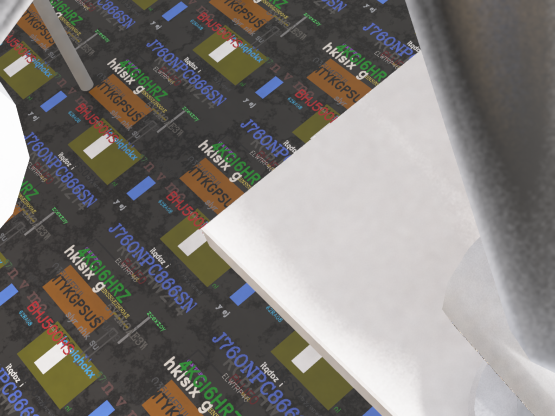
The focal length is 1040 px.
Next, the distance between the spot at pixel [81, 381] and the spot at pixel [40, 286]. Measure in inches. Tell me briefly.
~8.4 inches
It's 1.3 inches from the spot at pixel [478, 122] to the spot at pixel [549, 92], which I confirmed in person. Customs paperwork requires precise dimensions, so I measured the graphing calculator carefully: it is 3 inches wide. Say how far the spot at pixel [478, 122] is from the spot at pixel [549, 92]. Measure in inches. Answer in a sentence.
The answer is 1.3 inches.
